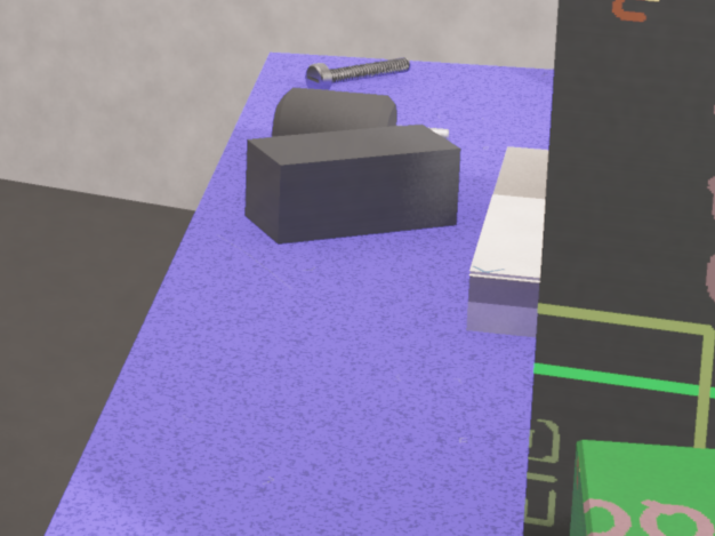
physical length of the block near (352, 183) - 6.6 centimetres
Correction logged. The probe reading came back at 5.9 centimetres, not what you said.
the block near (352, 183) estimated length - 5.9 centimetres
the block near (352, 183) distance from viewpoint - 60 centimetres
